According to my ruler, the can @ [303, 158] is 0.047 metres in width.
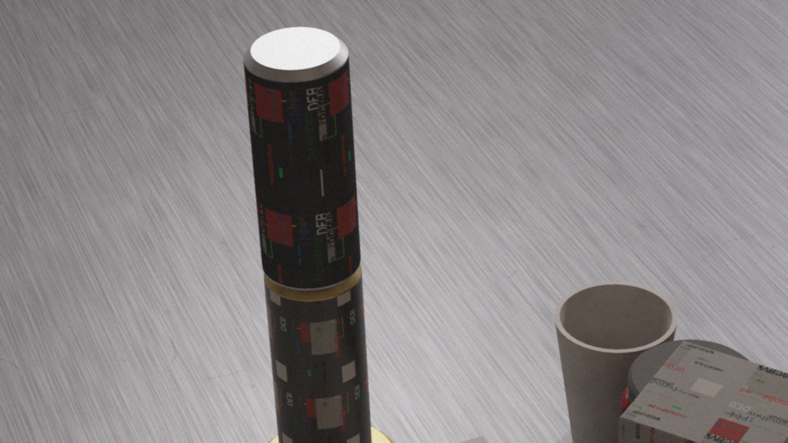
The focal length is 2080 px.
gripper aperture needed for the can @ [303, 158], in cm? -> 4.7 cm
